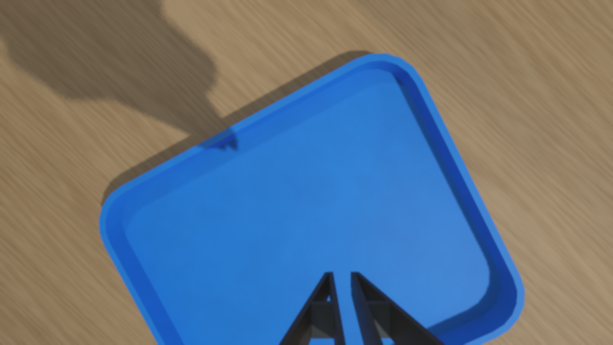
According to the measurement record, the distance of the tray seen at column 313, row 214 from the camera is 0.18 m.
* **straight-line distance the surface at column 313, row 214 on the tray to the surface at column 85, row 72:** 0.198 m
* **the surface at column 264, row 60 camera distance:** 0.178 m
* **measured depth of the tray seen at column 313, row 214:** 0.18 m
